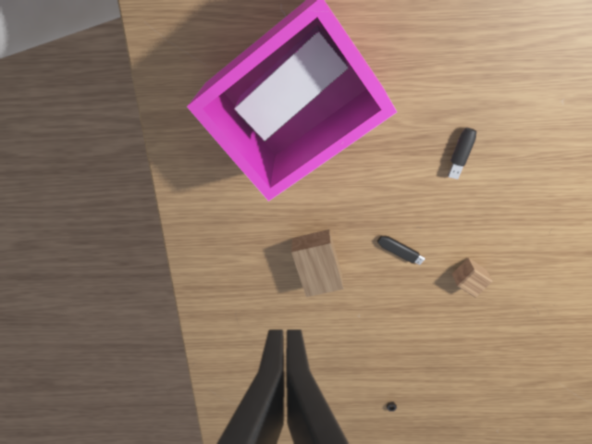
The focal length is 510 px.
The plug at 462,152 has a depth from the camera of 40.4 cm.
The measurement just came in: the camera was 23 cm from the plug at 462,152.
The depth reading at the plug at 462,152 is 23 cm.
